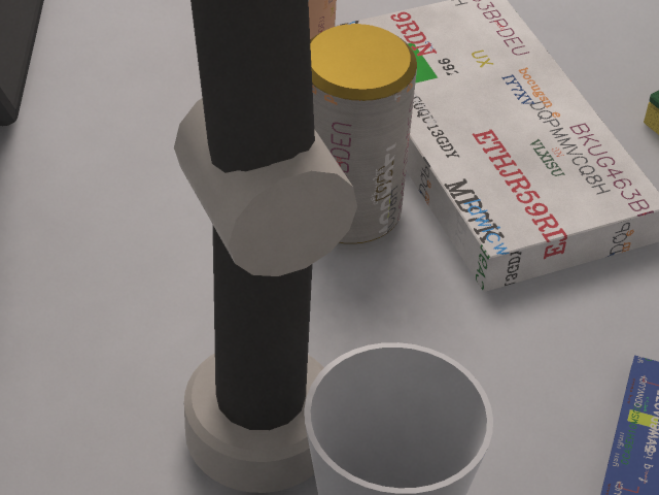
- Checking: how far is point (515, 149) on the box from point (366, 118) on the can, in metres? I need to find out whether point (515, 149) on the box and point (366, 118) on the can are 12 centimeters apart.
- I'd say 0.137 meters.
